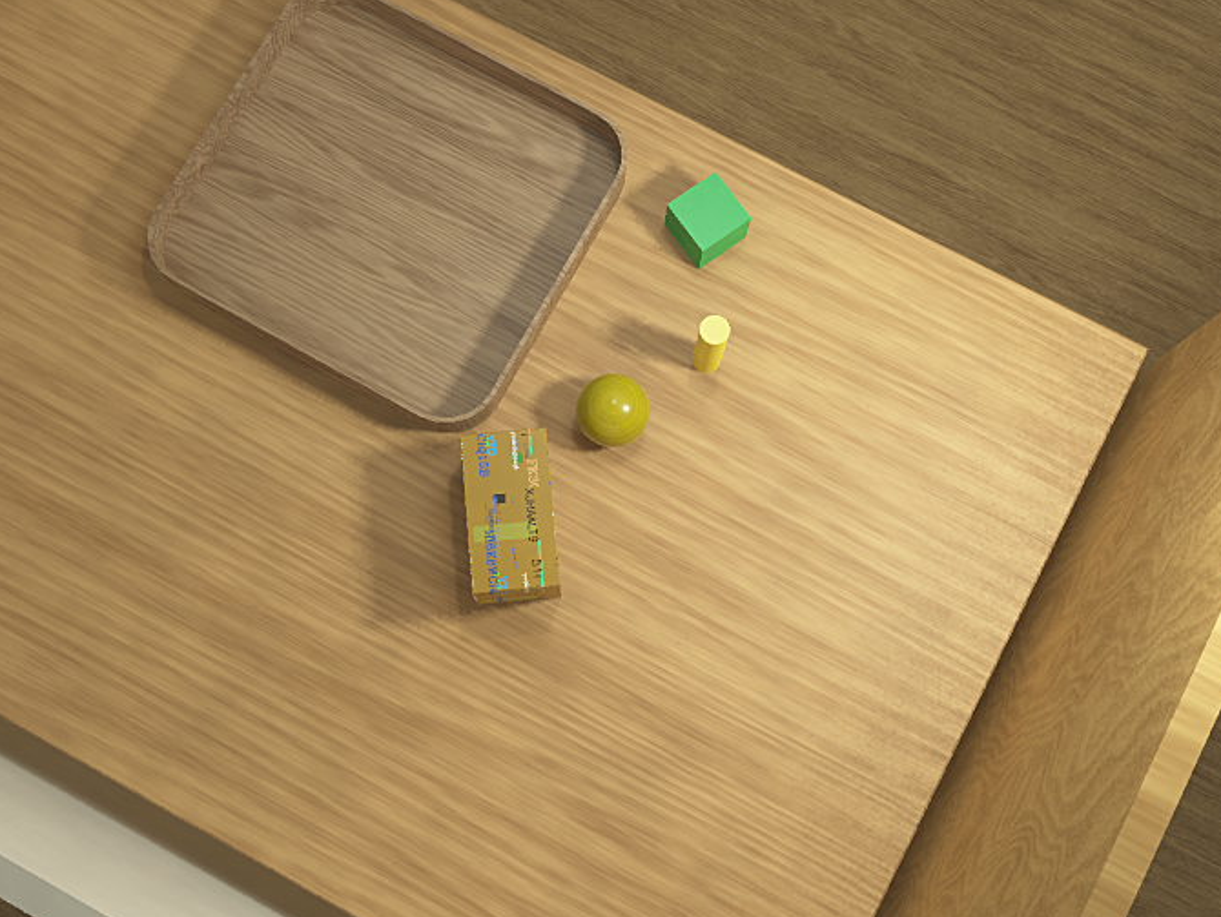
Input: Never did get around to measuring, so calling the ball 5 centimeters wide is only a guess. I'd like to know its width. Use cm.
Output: roughly 6 centimetres
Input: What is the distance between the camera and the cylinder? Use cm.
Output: It's 125 centimetres away.
